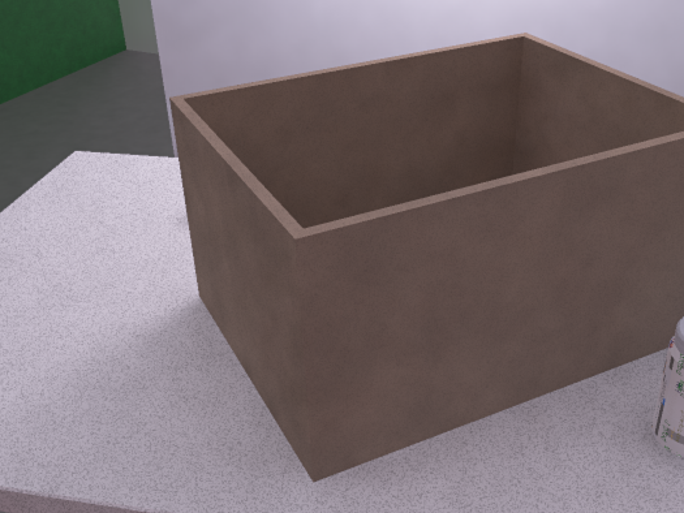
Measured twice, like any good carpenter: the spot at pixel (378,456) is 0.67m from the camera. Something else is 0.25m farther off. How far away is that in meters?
0.92
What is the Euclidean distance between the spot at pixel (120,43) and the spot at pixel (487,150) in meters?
4.21
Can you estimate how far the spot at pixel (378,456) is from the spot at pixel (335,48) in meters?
0.91
